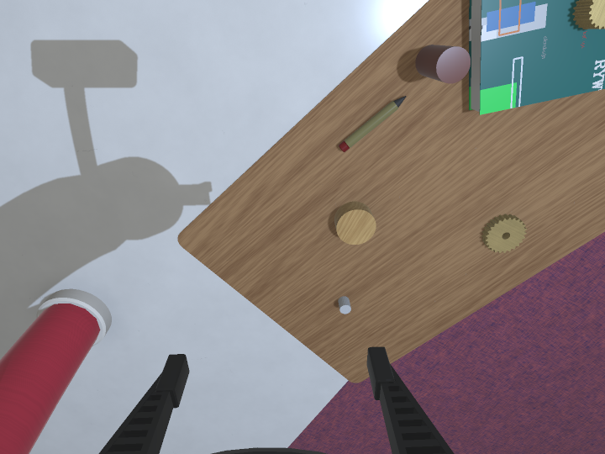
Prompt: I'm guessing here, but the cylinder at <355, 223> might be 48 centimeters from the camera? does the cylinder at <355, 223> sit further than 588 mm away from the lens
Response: No.

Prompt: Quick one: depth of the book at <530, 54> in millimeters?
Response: ~358 mm.

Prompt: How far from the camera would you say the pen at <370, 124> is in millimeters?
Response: ~401 mm.

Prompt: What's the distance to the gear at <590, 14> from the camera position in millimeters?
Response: ~326 mm.

